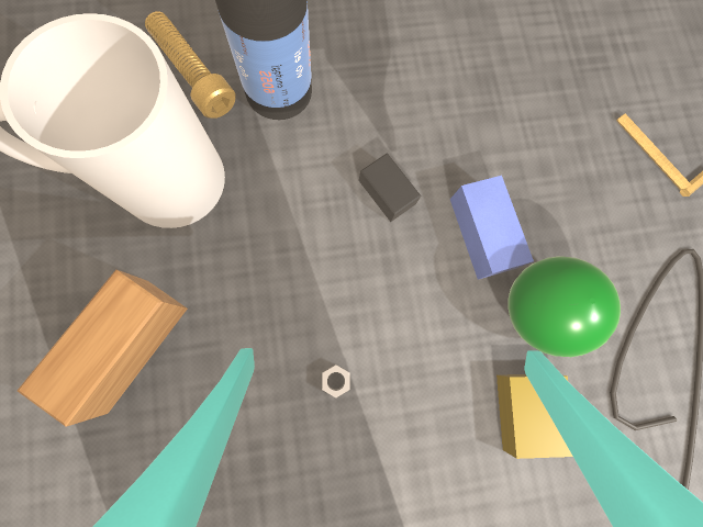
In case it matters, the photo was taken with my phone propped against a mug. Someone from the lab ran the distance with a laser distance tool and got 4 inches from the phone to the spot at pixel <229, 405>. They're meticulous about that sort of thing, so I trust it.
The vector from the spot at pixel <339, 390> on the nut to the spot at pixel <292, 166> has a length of 5 inches.
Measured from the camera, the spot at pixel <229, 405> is 4 inches away.
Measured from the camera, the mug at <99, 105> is 8 inches away.
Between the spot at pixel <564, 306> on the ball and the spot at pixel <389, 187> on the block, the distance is 4 inches.
